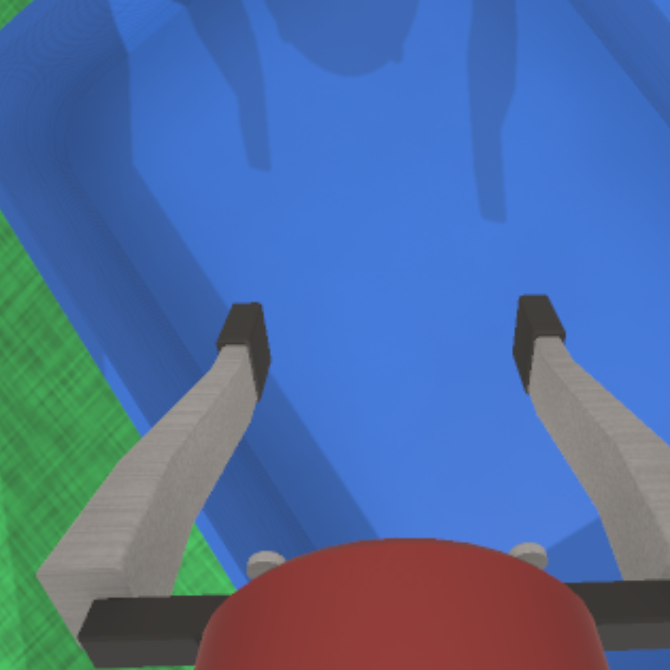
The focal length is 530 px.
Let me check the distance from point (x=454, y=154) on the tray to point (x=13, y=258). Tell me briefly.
Looks like 0.175 metres.
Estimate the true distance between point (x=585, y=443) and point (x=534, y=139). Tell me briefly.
It comes to 0.101 metres.
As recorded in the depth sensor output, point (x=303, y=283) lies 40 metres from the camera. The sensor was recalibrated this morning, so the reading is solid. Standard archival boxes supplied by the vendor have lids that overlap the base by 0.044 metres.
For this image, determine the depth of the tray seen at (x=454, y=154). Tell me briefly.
The tray seen at (x=454, y=154) sits about 0.166 metres away.
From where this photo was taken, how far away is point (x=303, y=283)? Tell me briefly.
40 metres can't be right. It looks like about 0.187 metres.
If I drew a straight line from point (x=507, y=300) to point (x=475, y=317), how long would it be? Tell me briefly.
They're about 0.012 metres apart.
